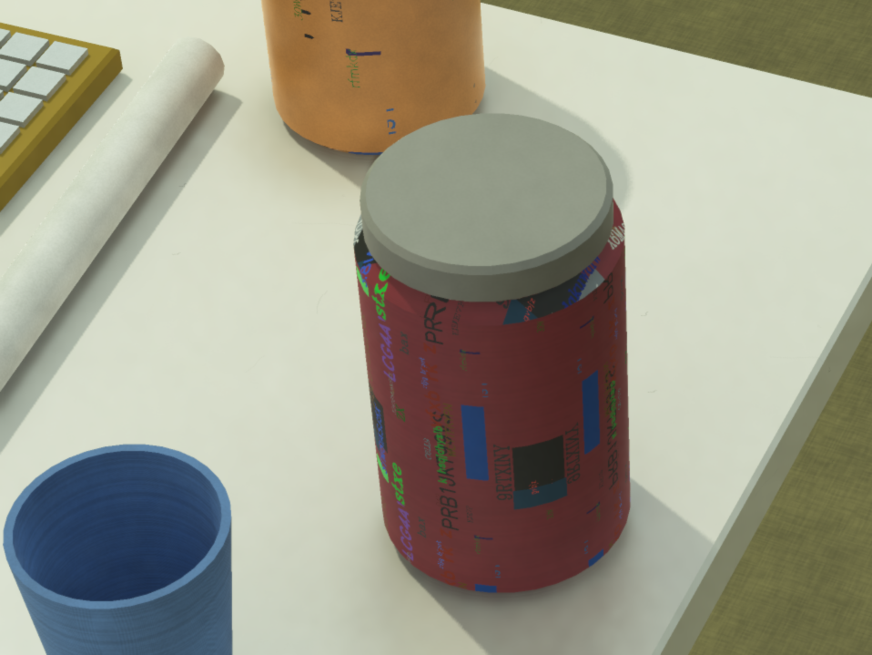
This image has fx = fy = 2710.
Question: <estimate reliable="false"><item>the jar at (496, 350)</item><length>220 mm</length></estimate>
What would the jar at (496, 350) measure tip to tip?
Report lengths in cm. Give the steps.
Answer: Depth ≈ 91.2 cm
Endpoints: (475, 114), (527, 589)
Size in the image = √((527 - 475)² + (589 - 114)²) = 478 px
True size = depth × size in the image / focal length = 91.2 × 478 / 2710 = 16.1 cm
